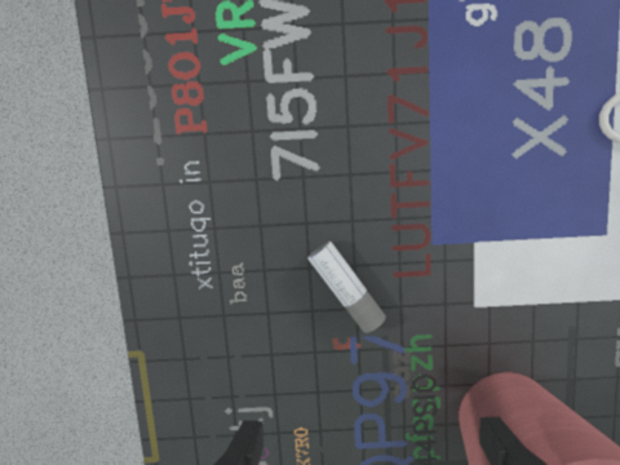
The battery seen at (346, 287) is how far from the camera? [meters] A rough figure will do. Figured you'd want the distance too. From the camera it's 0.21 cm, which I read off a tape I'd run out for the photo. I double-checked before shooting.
0.21 cm can't be right. It looks like about 0.21 m.

